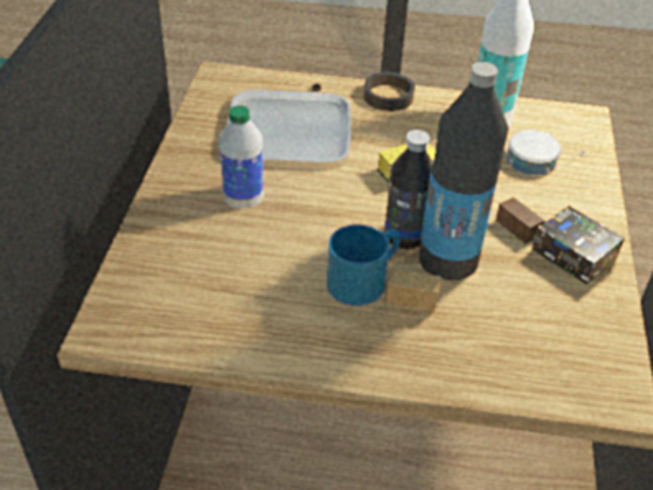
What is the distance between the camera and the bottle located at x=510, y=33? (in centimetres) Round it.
about 132 centimetres
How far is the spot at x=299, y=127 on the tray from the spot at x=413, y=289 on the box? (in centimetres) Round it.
about 44 centimetres
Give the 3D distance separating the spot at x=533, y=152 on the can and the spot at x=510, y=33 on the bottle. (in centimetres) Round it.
about 19 centimetres
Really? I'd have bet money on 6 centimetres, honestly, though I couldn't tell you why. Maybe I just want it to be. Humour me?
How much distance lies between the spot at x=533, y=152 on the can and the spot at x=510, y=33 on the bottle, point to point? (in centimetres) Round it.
about 19 centimetres
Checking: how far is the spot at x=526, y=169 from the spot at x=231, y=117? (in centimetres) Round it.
about 49 centimetres
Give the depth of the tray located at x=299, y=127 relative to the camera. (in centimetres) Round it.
about 144 centimetres
